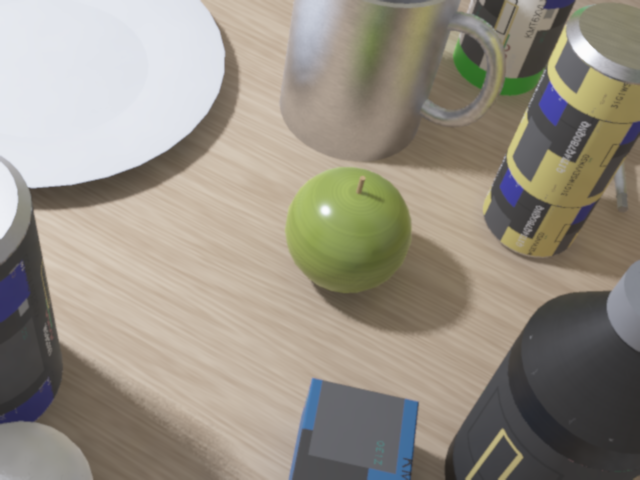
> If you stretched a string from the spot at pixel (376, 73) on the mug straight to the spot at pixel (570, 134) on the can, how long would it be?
about 4.1 inches
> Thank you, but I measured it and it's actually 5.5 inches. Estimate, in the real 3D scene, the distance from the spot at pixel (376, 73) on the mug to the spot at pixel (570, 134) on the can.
5.5 inches
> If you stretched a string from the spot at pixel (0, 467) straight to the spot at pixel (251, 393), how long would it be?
about 6.6 inches
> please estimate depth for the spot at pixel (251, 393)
about 20.8 inches
